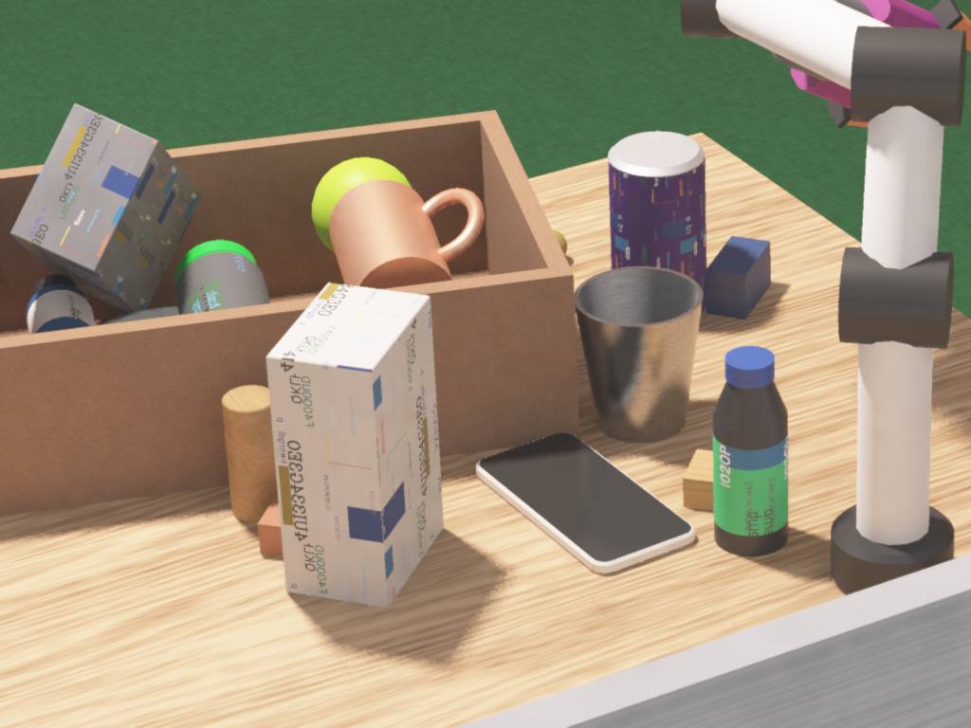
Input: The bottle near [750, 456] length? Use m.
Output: about 0.13m
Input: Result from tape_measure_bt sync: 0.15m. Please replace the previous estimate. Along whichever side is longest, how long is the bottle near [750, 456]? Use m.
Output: 0.15m
